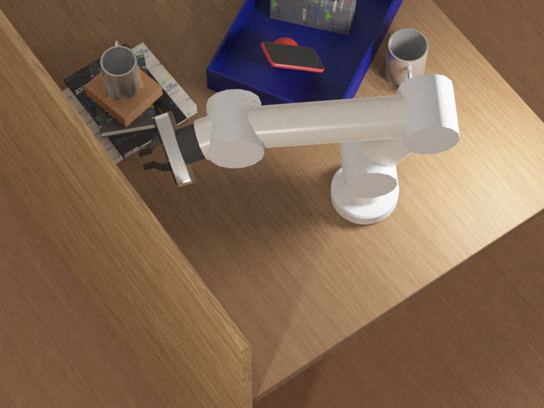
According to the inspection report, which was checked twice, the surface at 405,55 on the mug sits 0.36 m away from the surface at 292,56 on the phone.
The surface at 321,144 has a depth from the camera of 4.32 m.
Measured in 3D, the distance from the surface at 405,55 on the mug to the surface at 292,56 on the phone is 0.36 m.
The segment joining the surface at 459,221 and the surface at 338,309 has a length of 0.42 m.
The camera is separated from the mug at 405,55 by 4.45 m.
